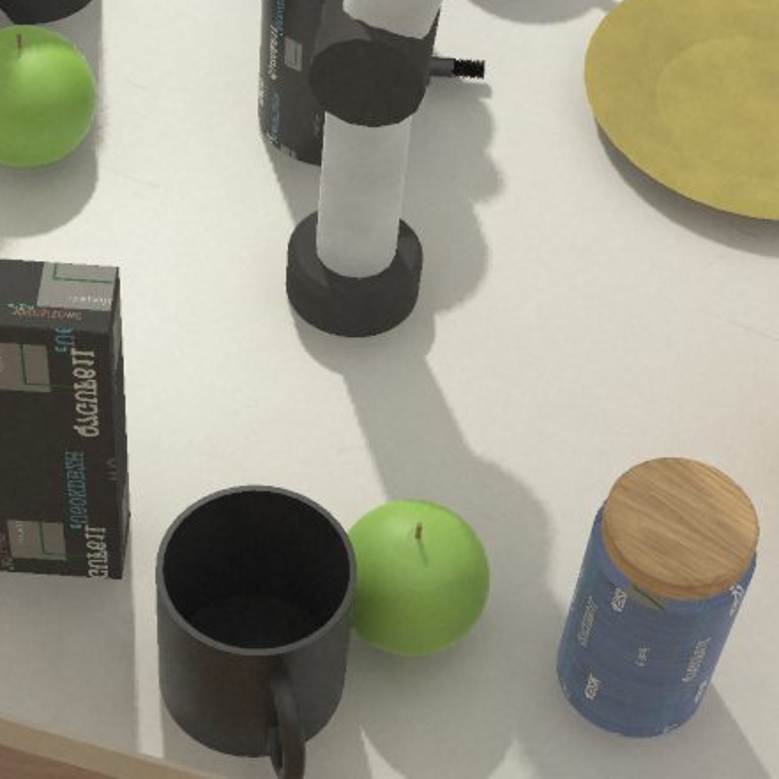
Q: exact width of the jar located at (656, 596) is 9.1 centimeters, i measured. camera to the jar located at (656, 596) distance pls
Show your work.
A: Real size ~ 9.1 cm, as given
Edge pixels: (580, 572), (731, 622)
Apparent size = sqrt((731 - 580)**2 + (622 - 572)**2) = 159 px
Focal length ~ 1980 px
Distance from the camera = focal length * real size / apparent size = 1980 * 9.1 / 159 = 113.3 cm
